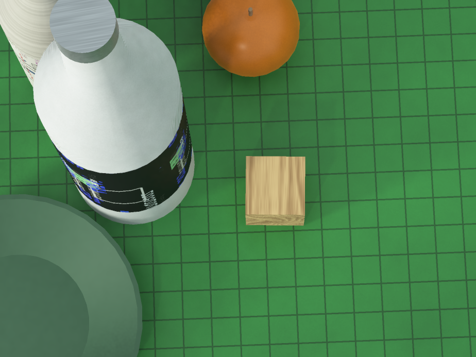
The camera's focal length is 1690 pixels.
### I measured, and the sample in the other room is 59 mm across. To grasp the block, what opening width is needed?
Roughly 35 mm

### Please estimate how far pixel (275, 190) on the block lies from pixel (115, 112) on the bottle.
Roughly 201 mm

